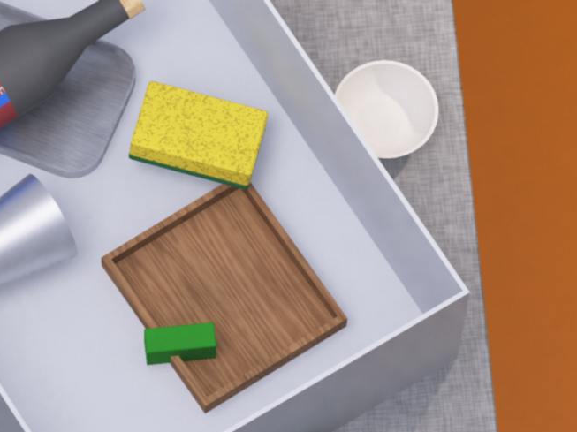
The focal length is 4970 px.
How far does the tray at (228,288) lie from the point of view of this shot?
4.55 m.
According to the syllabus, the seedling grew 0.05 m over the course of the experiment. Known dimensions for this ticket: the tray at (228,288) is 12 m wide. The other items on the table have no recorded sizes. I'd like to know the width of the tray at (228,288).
It looks closer to 0.13 m, so I'd double-check that 12 m.
